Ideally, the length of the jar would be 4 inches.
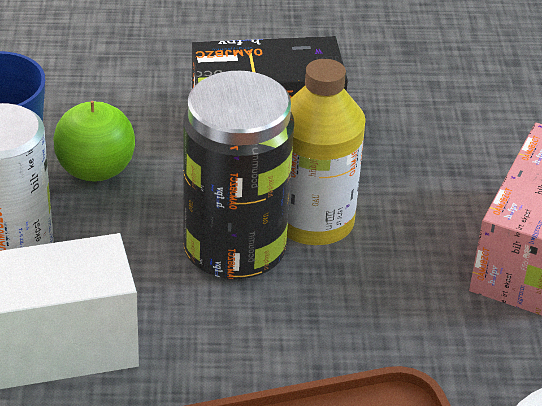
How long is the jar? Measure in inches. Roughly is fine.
6 inches.
